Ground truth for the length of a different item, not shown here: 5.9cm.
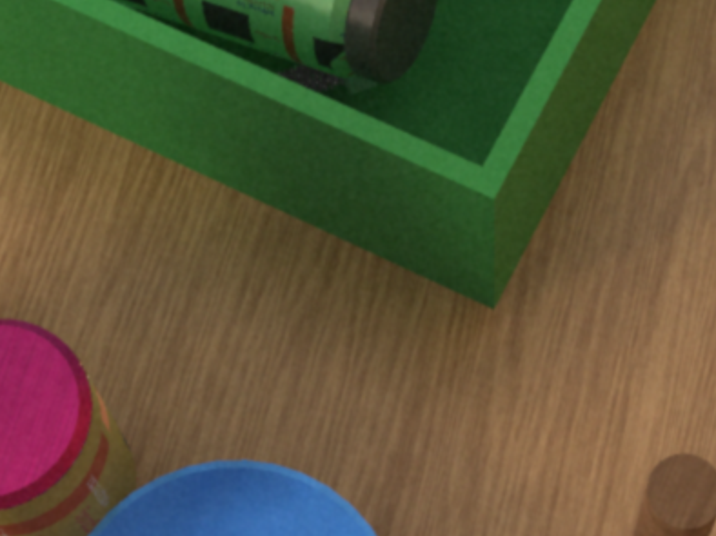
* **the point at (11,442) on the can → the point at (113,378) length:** 12.6cm
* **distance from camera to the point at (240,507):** 81.9cm
